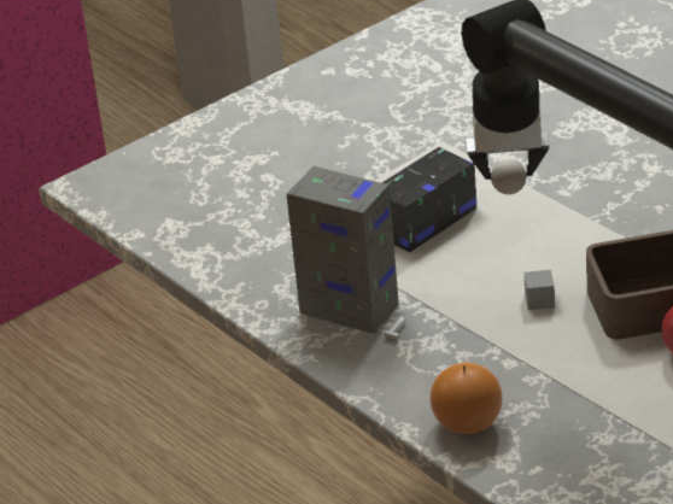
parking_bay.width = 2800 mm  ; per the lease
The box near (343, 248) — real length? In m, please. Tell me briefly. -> Roughly 0.19 metres.
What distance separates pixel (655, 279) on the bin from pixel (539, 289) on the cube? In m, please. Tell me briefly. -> Somewhere around 0.15 metres.
